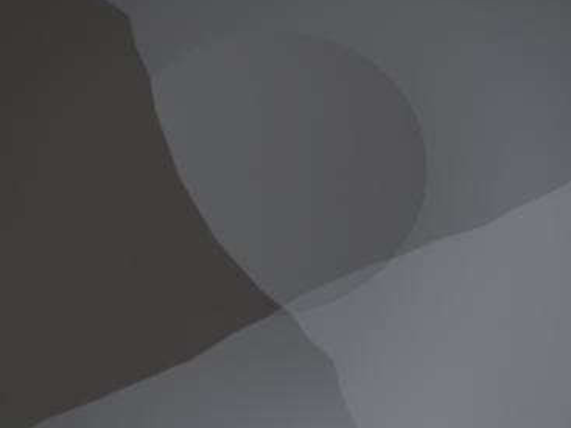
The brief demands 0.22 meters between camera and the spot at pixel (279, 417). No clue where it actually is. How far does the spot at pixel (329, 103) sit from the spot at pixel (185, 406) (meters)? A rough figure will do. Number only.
0.08
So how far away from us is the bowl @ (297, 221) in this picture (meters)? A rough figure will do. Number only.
0.25
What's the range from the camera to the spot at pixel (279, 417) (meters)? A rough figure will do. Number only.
0.27
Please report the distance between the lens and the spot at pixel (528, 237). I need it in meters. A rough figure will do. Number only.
0.25
